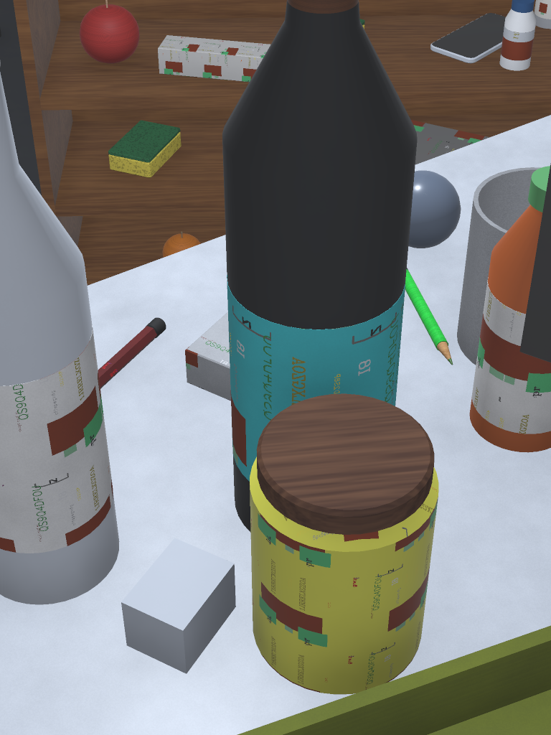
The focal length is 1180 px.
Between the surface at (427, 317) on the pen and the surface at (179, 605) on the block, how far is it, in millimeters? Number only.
308
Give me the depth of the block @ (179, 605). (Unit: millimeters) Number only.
577
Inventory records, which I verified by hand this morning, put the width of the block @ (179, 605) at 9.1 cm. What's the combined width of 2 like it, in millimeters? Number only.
182
